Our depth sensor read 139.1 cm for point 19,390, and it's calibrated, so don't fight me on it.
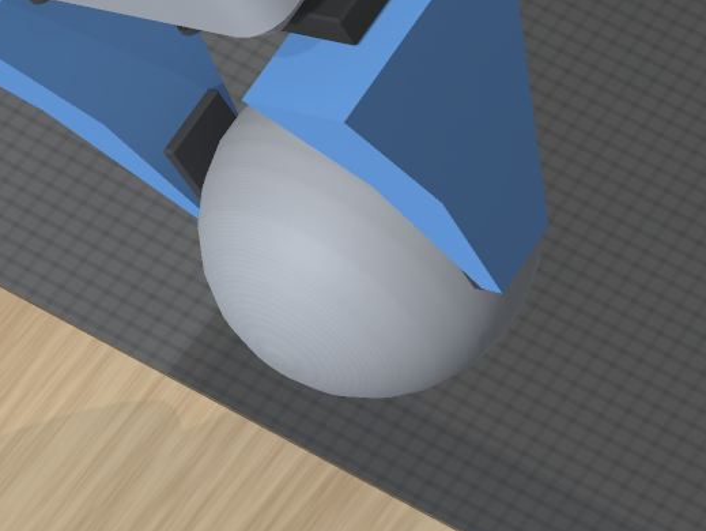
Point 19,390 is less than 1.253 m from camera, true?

no

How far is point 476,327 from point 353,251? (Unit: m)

0.033 m

